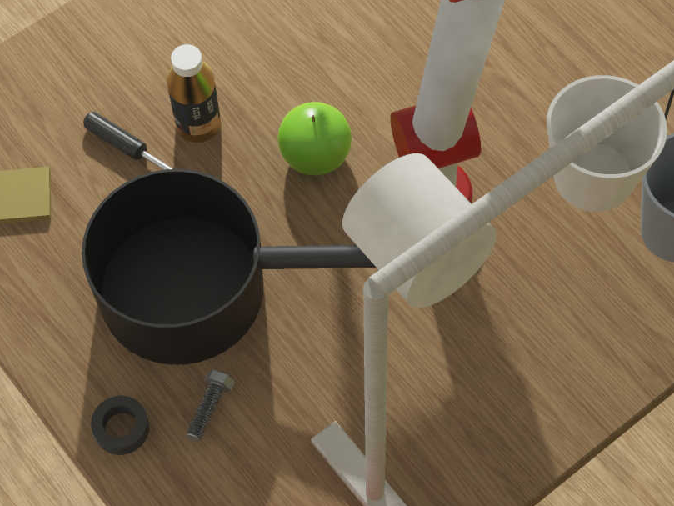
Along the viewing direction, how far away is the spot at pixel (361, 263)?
Maybe 1.519 m.

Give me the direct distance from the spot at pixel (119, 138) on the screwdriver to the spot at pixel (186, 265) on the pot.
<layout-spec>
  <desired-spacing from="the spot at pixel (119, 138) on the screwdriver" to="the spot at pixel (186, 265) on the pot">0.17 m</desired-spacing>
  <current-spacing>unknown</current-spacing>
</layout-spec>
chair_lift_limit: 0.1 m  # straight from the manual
Somewhere around 0.159 m.

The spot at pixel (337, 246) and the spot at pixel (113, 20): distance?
0.431 m or so.

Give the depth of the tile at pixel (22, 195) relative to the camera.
Maybe 1.671 m.

